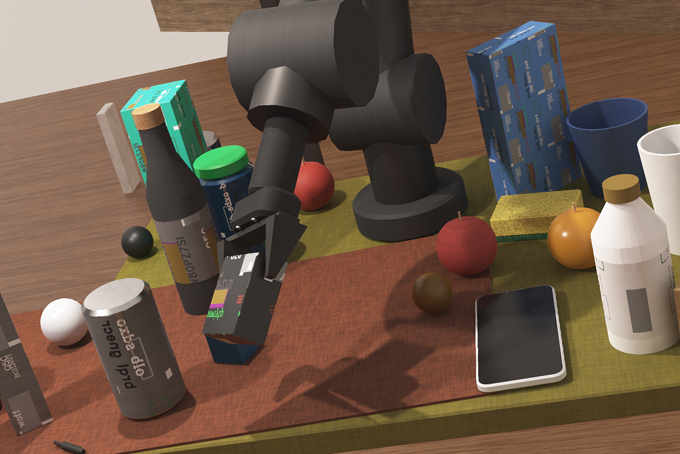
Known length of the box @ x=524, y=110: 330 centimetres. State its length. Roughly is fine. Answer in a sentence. I think there's been a mix-up: it looks like 18 centimetres, not 330 centimetres.
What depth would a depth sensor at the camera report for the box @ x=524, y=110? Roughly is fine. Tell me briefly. 130 centimetres.
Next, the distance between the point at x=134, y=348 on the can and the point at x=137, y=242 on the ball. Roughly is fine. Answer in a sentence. That's roughly 38 centimetres.
